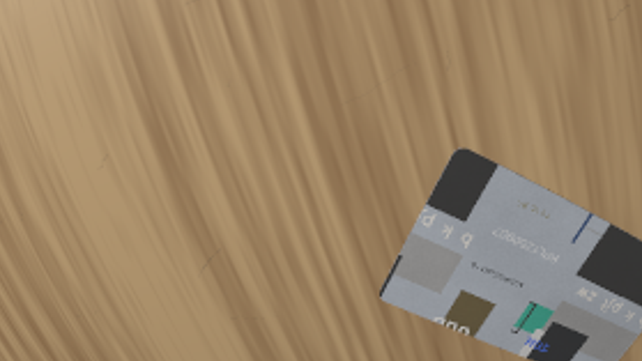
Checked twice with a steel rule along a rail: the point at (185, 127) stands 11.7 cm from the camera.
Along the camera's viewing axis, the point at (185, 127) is 11.7 cm out.
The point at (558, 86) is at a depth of 9.8 cm.
